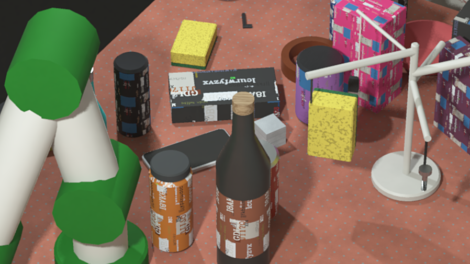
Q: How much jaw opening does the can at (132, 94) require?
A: About 5 cm
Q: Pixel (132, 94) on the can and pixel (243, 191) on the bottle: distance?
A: About 36 cm
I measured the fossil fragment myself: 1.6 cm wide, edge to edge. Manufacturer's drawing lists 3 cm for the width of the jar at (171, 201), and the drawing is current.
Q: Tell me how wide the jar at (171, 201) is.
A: 3 cm
